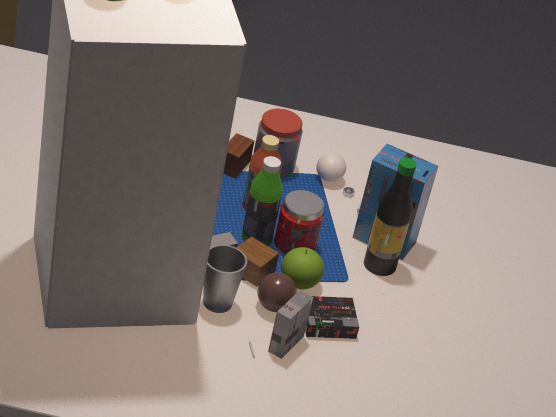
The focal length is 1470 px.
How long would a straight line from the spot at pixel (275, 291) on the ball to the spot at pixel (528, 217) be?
0.62 m

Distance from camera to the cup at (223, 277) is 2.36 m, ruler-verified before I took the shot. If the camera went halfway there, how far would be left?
That would be 1.18 m.

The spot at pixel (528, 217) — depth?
2.76 m.

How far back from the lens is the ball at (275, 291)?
The camera is 2.4 m from the ball at (275, 291).

